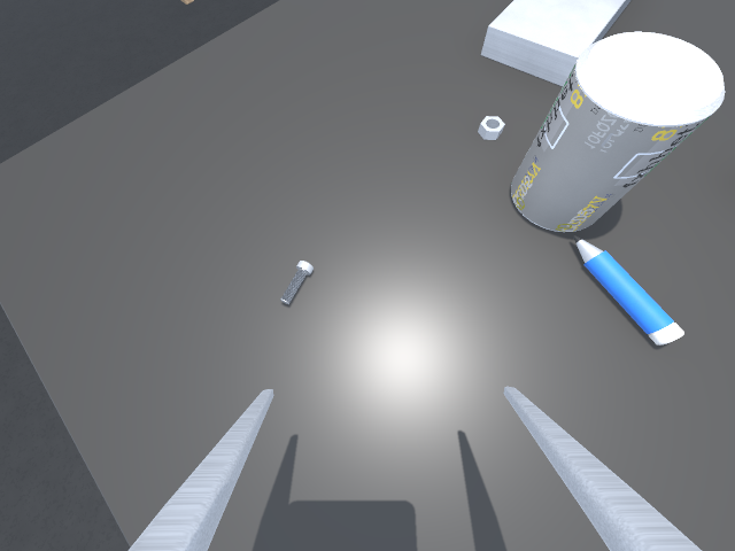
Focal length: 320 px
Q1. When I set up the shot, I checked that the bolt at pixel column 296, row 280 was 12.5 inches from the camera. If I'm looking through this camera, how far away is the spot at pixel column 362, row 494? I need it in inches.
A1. 9.9

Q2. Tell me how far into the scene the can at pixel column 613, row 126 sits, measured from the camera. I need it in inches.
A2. 8.7

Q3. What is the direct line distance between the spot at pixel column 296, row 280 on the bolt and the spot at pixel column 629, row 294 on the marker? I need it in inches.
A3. 12.2

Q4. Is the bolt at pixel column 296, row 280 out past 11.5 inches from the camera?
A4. yes

